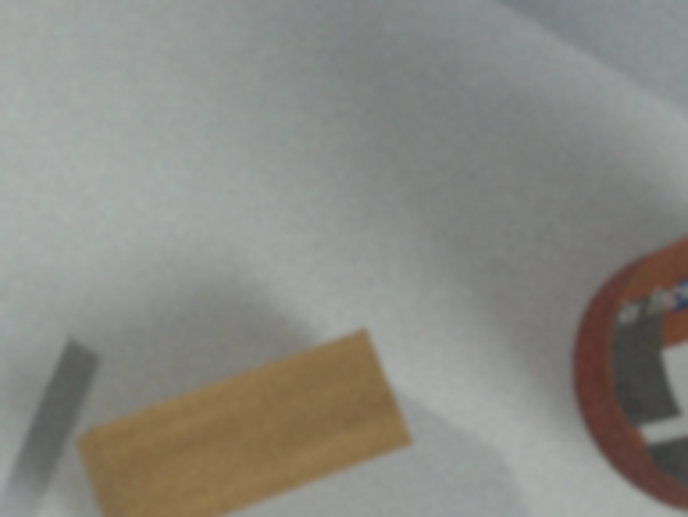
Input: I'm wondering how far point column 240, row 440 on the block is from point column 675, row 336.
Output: 82 mm
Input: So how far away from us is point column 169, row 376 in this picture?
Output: 299 mm
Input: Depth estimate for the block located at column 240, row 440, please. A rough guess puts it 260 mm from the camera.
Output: 276 mm
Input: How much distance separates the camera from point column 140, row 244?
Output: 303 mm
